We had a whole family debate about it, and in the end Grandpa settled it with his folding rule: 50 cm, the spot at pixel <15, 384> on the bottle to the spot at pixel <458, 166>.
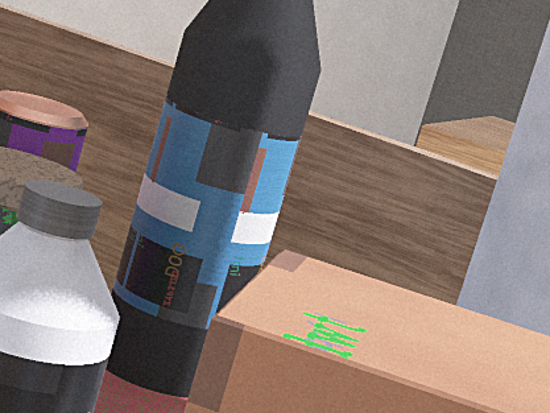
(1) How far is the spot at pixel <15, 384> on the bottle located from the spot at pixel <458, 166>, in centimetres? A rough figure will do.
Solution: 50 cm
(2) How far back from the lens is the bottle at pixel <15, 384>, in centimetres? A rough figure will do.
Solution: 59 cm
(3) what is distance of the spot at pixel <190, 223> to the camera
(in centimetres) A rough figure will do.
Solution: 85 cm
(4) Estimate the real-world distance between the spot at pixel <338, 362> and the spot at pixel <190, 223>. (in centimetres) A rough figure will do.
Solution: 57 cm
